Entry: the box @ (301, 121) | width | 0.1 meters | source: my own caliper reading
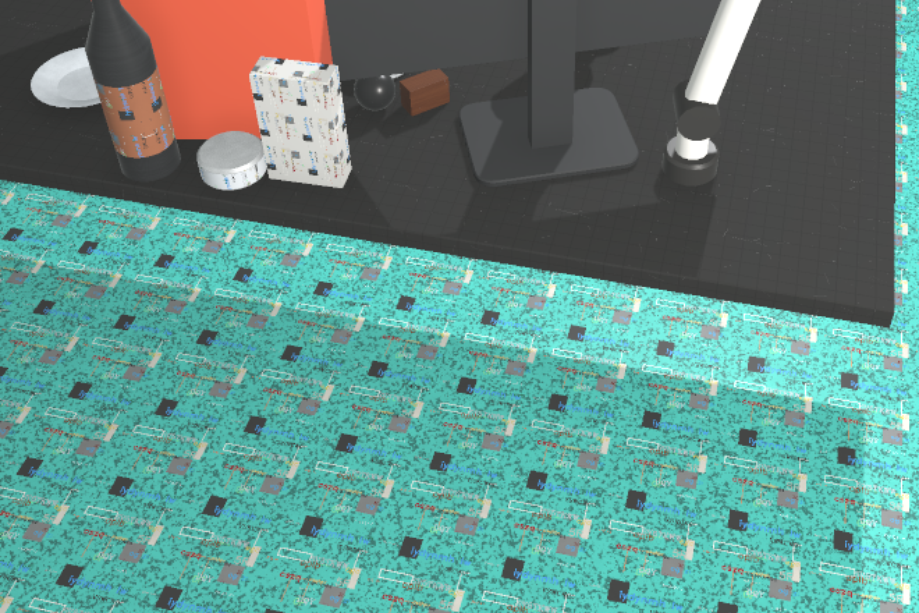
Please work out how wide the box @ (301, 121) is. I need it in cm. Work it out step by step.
Real size = 10.0 cm, as given
There's nothing to calculate: the width is 10.0 cm.
